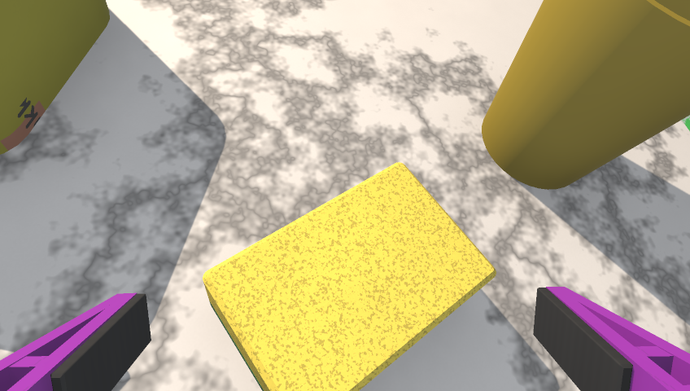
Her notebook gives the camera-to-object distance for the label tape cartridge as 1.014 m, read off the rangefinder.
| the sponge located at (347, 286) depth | 0.145 m. |
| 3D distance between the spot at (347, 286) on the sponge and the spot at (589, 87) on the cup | 0.117 m. |
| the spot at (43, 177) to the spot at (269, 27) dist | 0.138 m. |
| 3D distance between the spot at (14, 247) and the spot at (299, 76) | 0.148 m. |
